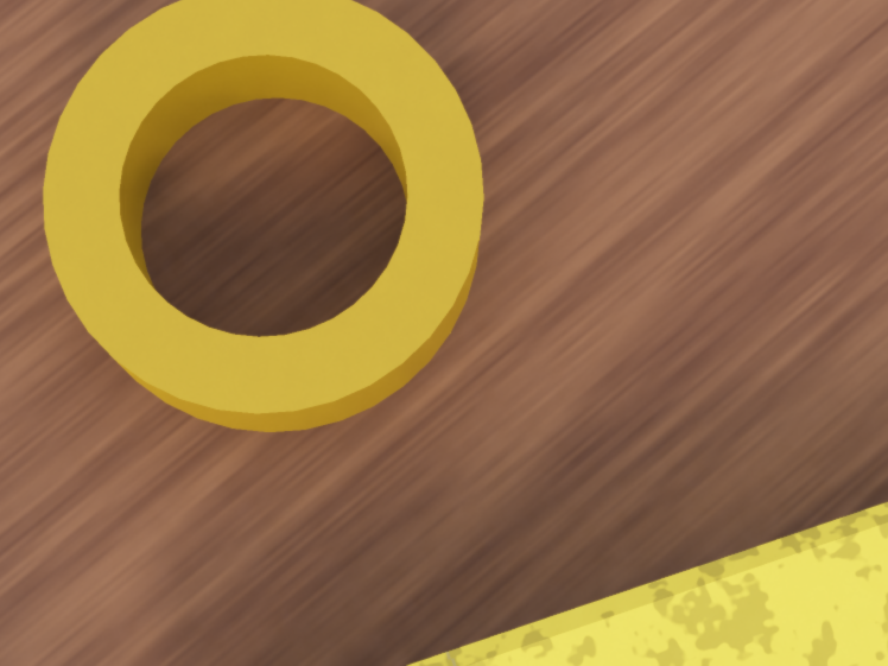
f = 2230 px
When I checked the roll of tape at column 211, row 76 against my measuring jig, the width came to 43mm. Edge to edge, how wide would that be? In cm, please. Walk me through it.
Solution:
Physical size ≈ 4.3 cm, as given
No estimate is needed, so the answer is 4.3 cm.
